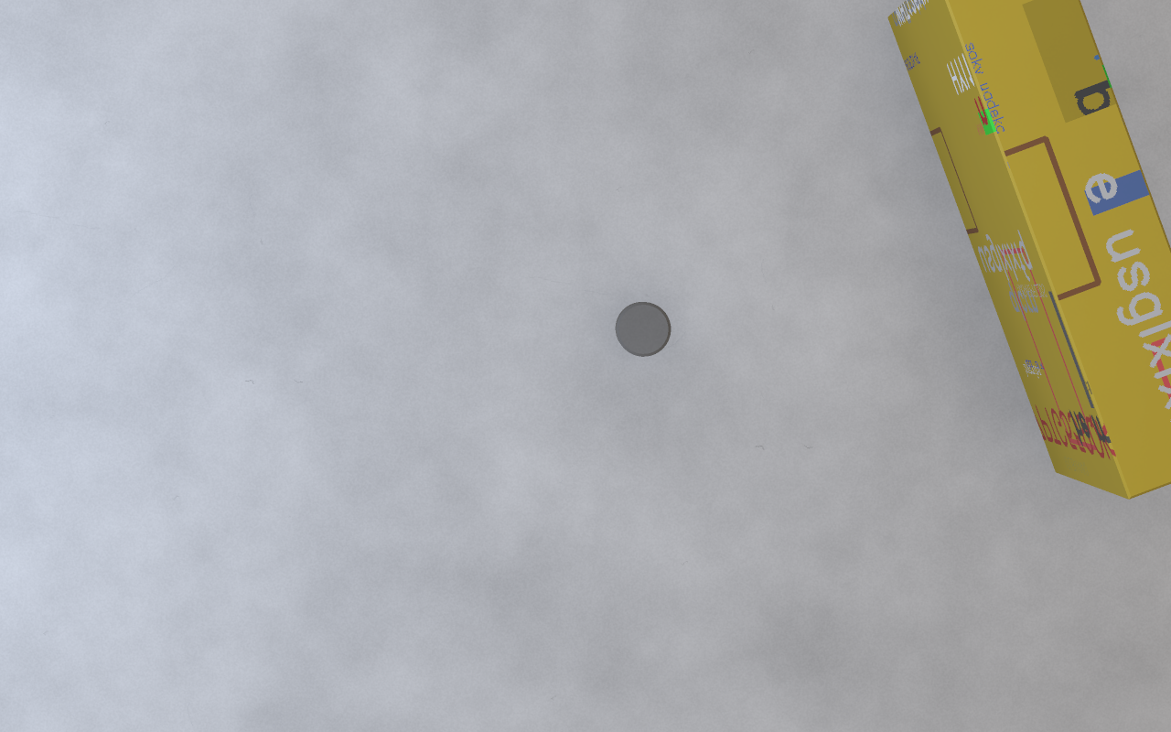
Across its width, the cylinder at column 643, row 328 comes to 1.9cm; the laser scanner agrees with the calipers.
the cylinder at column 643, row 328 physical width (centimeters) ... 1.9
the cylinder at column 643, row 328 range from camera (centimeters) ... 68.8
